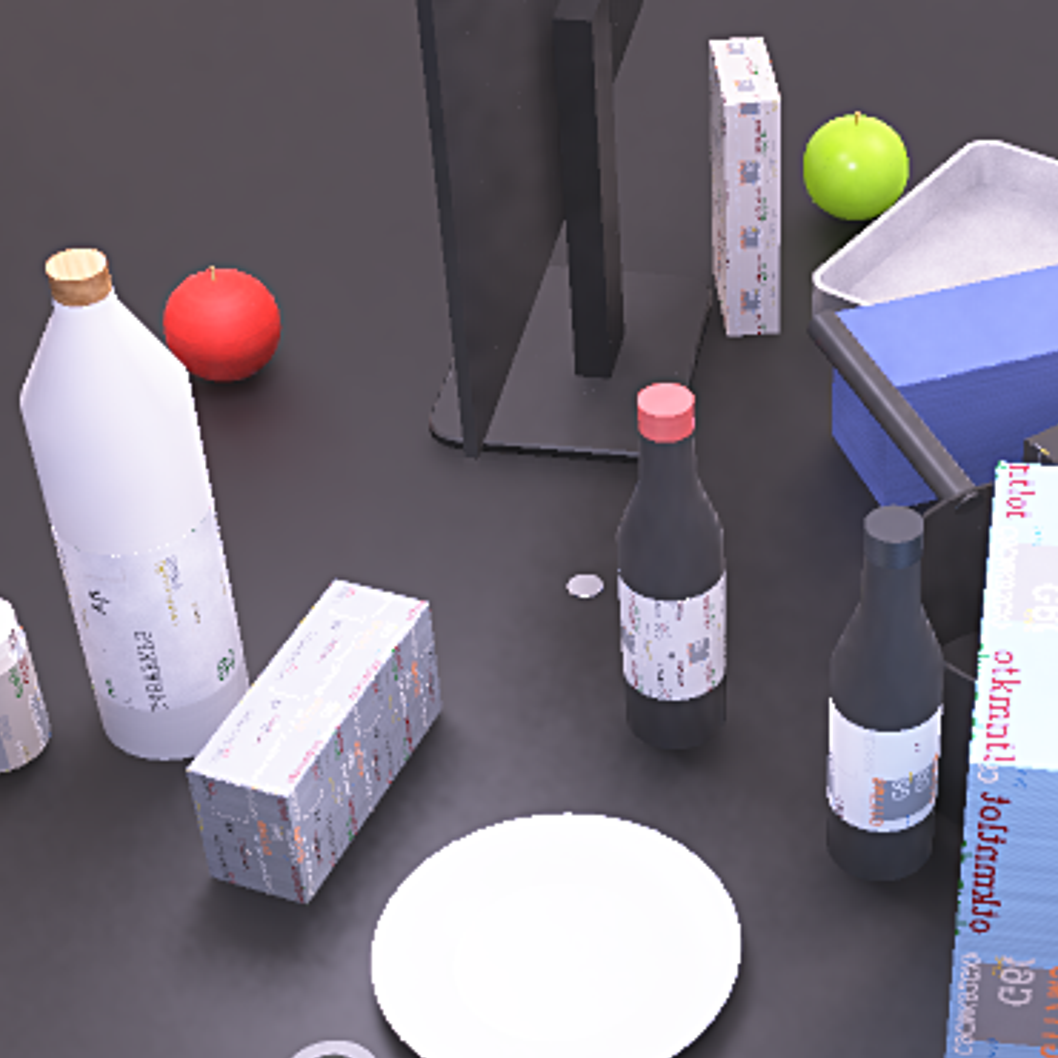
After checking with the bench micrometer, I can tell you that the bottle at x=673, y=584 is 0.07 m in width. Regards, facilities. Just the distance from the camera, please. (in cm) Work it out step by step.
Actual size ≈ 7.0 cm (given)
Edge pixels: (618, 568), (721, 564)
Size in the image = √((721 - 618)² + (568 - 564)²) = 103 px
Focal length ≈ 2390 px
Distance = focal length × actual size / size in the image = 2390 × 7.0 / 103 = 162.4 cm
